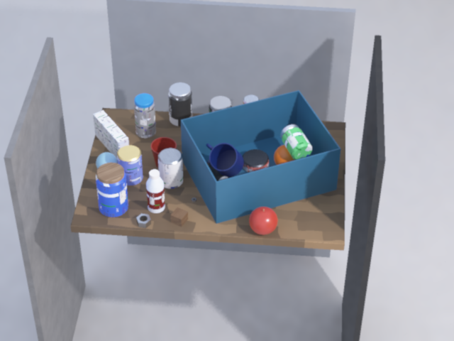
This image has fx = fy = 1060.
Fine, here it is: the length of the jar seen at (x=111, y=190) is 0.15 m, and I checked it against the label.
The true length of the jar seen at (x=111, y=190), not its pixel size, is 0.15 m.
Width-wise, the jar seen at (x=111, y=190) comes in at 0.08 m.
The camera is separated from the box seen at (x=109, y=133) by 3.02 m.
